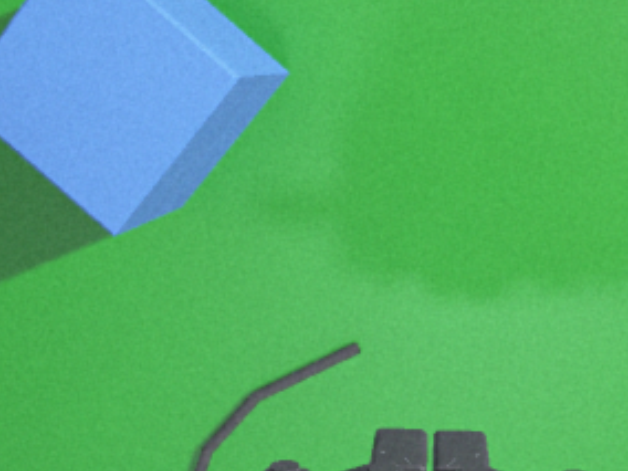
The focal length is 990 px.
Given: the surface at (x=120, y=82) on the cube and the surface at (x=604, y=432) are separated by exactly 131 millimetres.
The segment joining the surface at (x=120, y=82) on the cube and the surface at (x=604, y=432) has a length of 131 millimetres.
